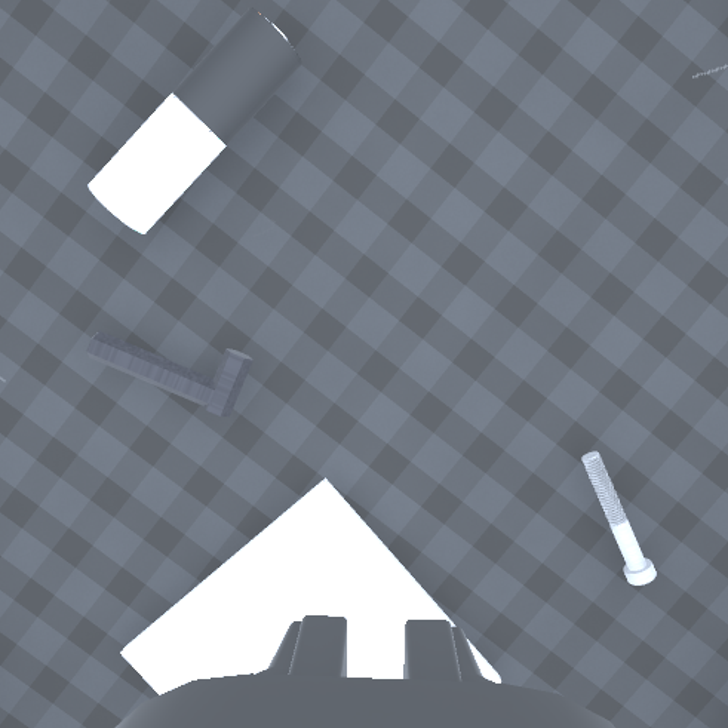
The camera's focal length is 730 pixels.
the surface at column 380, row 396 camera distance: 236 mm.
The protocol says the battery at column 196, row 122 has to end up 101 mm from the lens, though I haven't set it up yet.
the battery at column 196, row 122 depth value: 207 mm.
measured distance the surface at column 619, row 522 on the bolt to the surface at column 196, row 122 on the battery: 177 mm.
